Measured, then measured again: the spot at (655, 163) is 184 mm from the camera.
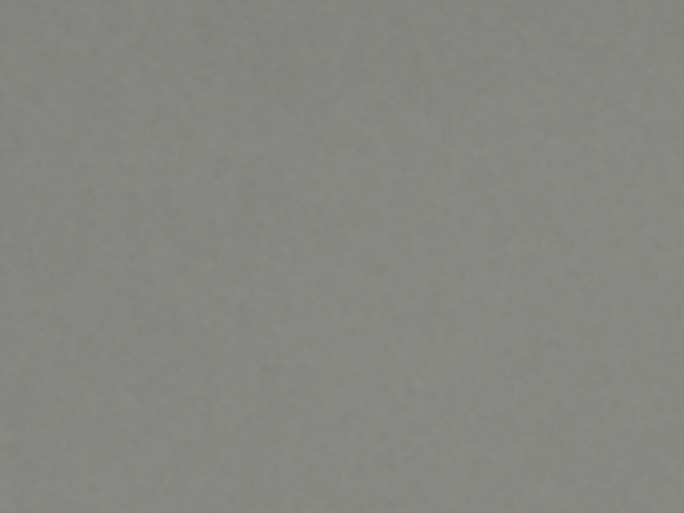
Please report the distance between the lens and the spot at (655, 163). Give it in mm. 184 mm
